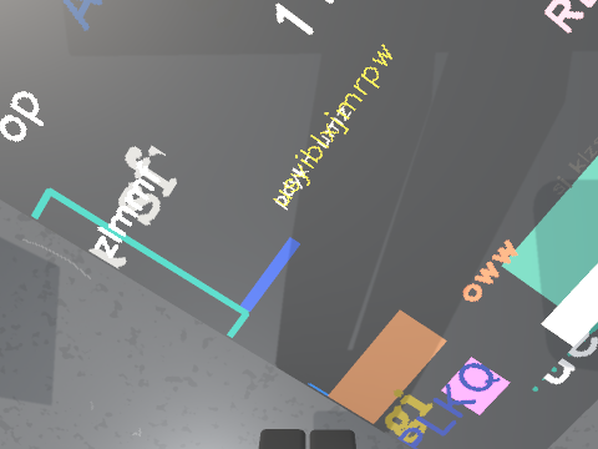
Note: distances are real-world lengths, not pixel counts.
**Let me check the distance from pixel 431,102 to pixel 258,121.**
It's about 0.03 m.

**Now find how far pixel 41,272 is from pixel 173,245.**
The distance is about 0.045 m.

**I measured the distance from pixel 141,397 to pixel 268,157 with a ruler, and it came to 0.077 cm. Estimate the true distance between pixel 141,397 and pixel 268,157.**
Roughly 0.077 m. The 0.077 cm figure must have the wrong number or unit.

